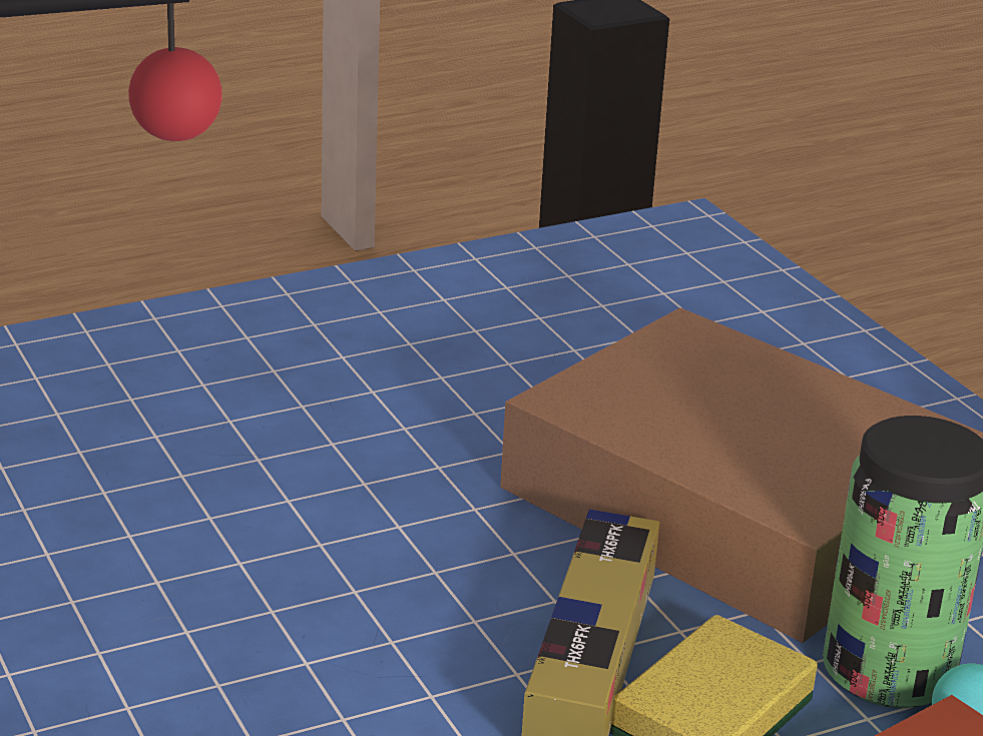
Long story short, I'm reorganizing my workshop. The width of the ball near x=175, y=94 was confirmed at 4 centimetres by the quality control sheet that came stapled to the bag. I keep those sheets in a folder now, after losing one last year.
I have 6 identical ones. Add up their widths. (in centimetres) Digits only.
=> 24
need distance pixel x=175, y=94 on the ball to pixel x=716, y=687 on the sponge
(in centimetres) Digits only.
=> 42.1
